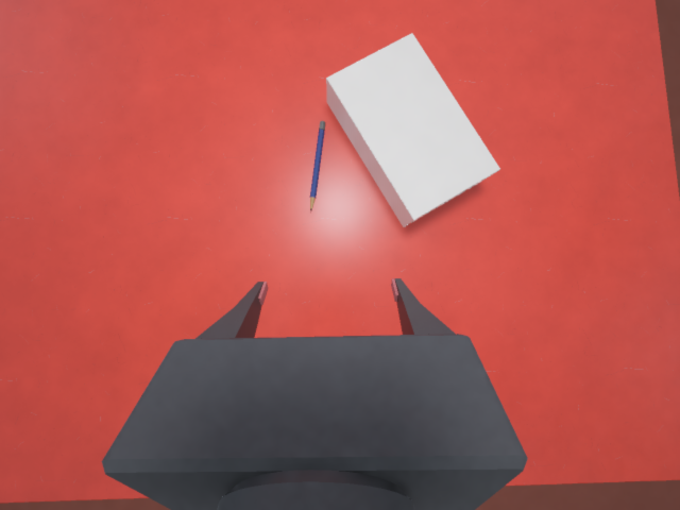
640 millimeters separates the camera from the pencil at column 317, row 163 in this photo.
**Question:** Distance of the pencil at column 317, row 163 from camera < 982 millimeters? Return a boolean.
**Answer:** True

